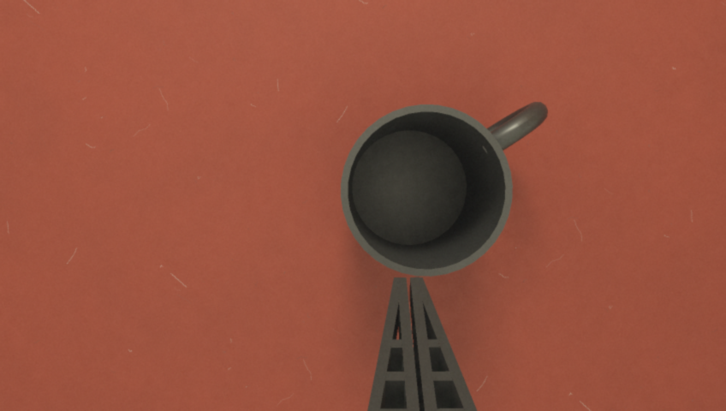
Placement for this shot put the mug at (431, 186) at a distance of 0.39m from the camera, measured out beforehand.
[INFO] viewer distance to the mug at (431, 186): 0.39m
